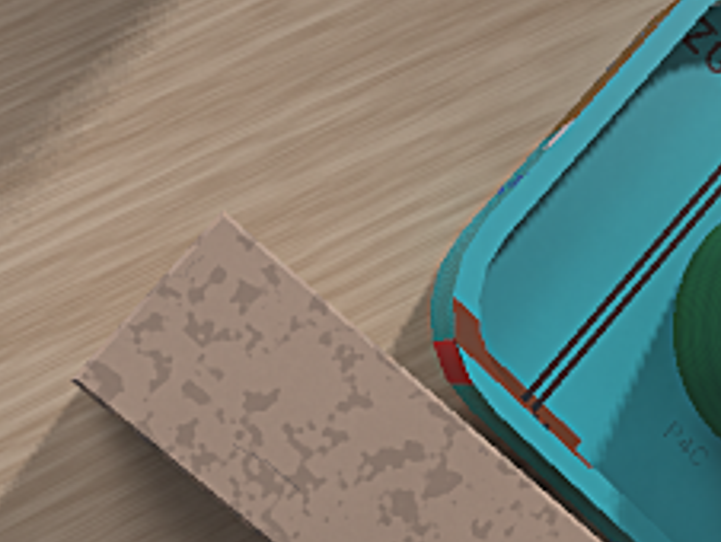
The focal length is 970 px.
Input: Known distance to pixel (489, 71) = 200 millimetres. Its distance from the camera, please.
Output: The stated value is 200 millimetres.
